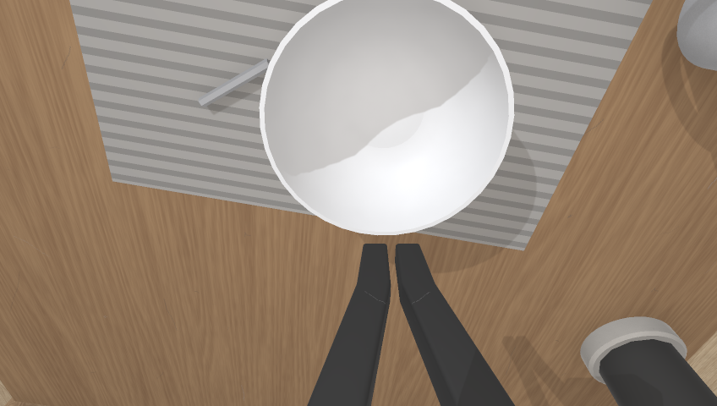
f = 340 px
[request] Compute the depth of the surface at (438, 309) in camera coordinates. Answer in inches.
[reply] 3.8 in
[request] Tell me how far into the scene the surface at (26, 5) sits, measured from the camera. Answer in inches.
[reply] 9.2 in
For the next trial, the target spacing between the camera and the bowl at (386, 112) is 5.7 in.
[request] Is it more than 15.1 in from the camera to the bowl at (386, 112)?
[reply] no
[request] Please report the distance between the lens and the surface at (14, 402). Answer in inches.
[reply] 20.1 in
